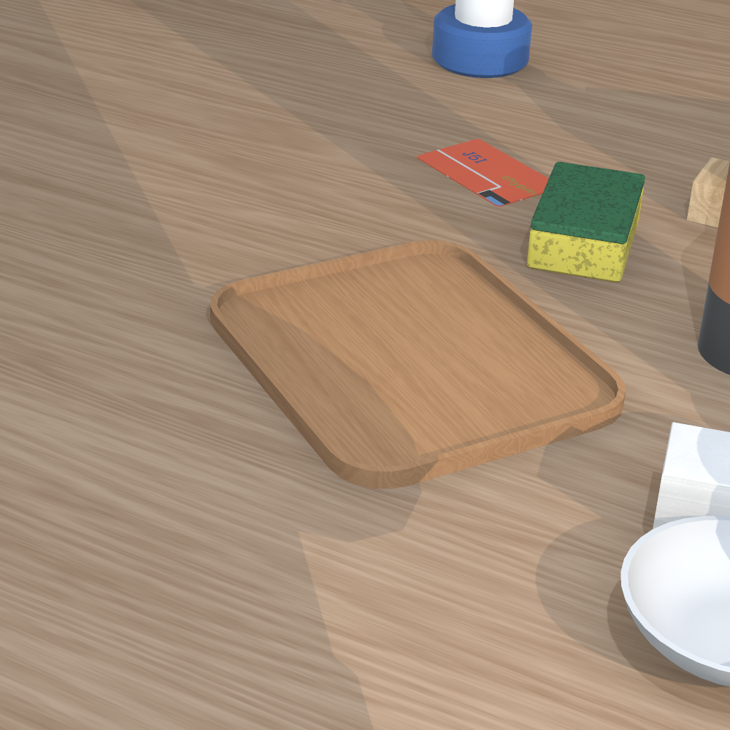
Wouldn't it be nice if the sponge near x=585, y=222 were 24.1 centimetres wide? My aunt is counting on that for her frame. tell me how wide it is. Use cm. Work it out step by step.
Depth: about 89.7 cm
Opposite edges: (534, 212), (635, 229)
Span in pixels = sqrt((635 - 534)^2 + (229 - 212)^2) = 102 px
Focal length: about 1550 px
Physical span = depth * span in pixels / focal length = 89.7 * 102 / 1550 = 5.9 cm
